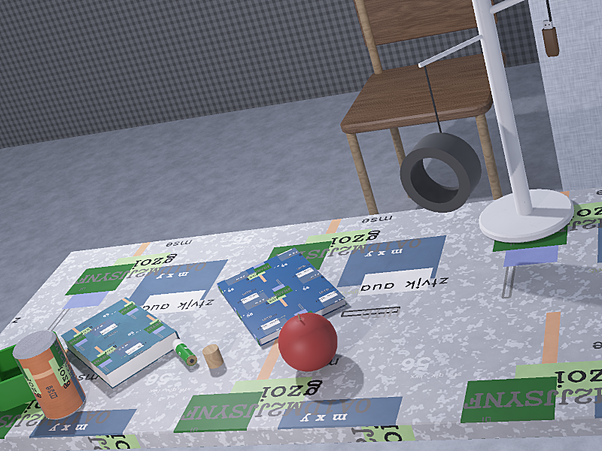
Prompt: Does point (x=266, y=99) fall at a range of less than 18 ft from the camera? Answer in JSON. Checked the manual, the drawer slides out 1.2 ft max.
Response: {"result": true}

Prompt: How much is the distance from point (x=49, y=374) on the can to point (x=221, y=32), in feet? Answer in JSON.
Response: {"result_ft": 10.4}

